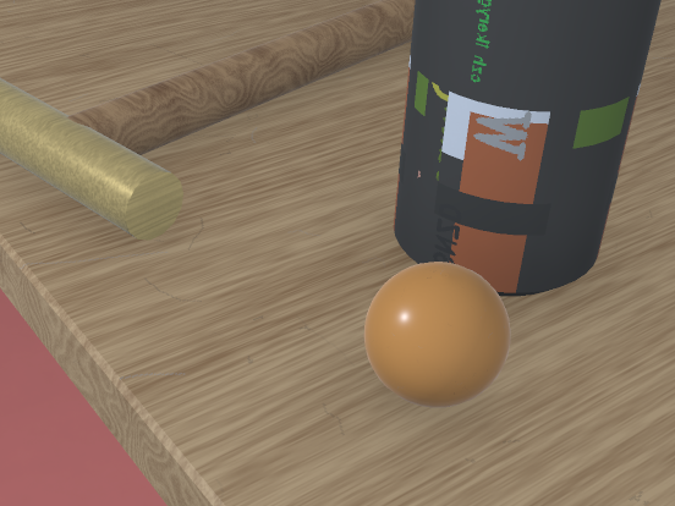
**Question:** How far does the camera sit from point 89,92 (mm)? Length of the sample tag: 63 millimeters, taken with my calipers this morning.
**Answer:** about 463 millimeters

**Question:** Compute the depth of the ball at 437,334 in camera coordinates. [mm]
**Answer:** about 272 millimeters

